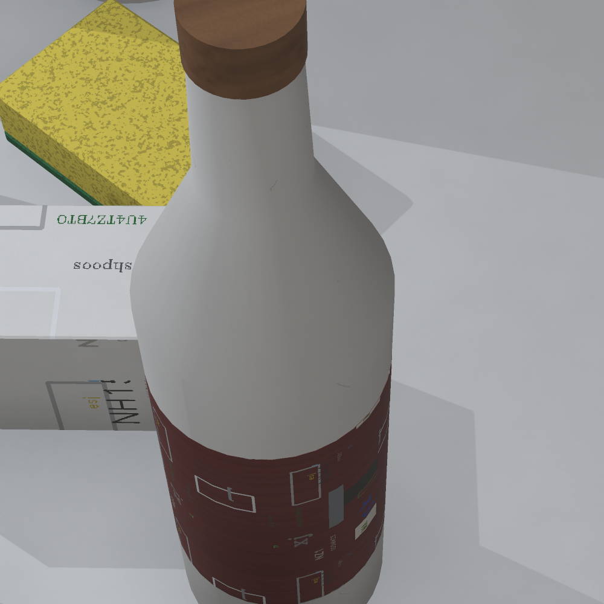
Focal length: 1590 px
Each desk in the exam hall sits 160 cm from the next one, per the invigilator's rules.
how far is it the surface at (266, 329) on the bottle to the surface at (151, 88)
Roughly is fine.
About 30 cm
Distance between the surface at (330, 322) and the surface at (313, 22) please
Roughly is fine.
About 36 cm
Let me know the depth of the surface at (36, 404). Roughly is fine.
About 63 cm
